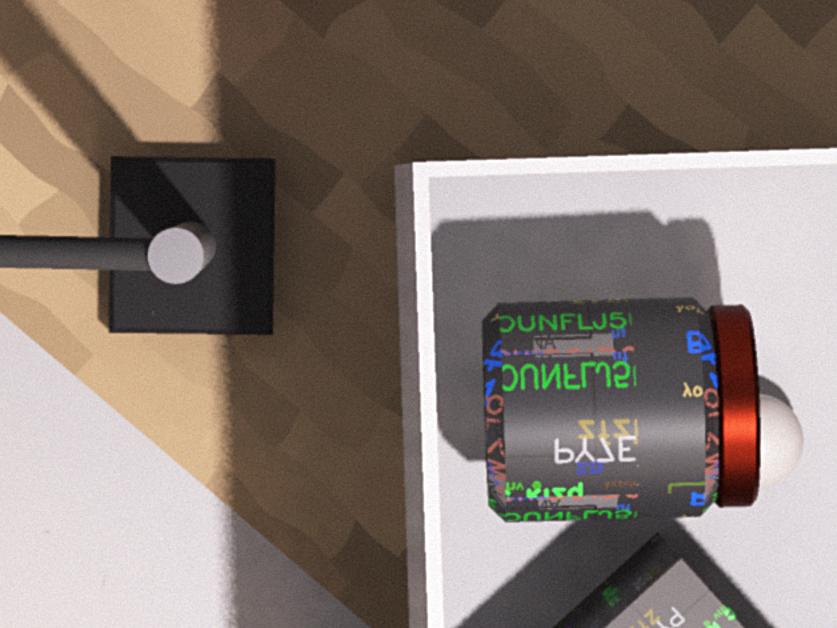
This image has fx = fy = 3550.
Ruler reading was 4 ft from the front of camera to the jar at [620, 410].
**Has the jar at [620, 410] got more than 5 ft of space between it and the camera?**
no

